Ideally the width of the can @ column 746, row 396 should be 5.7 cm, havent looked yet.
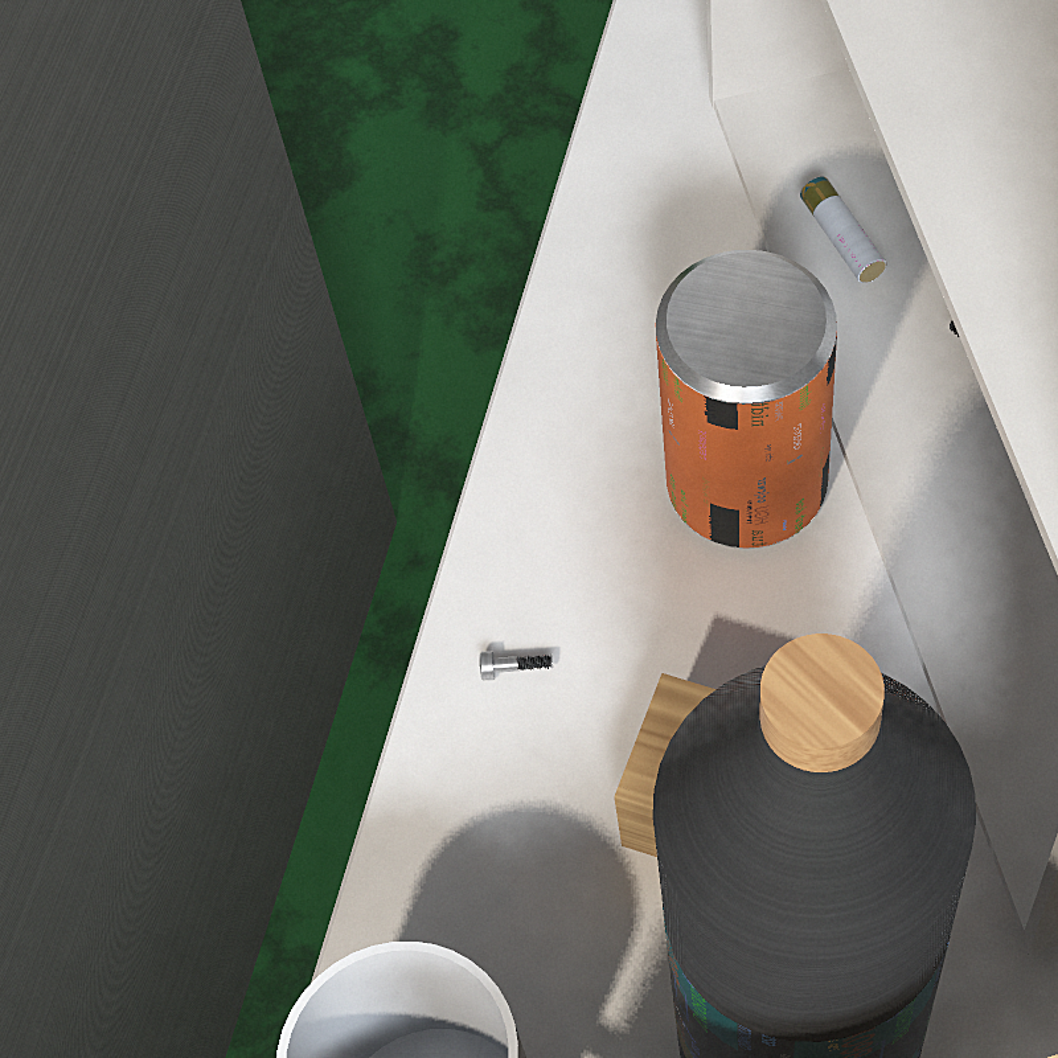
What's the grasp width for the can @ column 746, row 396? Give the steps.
Distance from the camera ~ 83.4 cm
Edge pixels: (660, 399), (832, 399)
Apparent size = 832 - 660 = 172 px
Focal length ~ 2260 px
True size = distance from the camera * apparent size / focal length = 83.4 * 172 / 2260 = 6.3 cm
